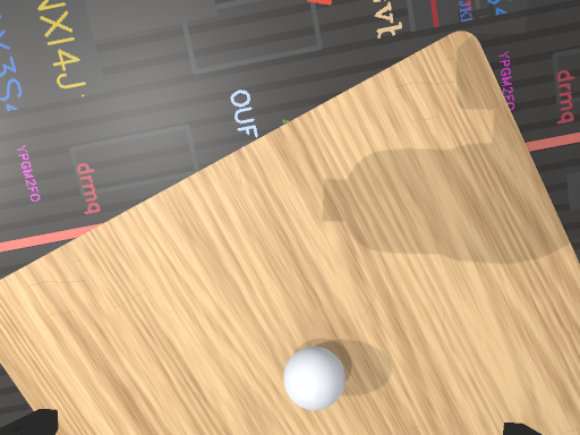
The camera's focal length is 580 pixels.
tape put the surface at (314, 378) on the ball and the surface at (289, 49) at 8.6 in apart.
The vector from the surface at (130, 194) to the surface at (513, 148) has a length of 10.4 in.
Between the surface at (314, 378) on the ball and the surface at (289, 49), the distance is 8.6 in.
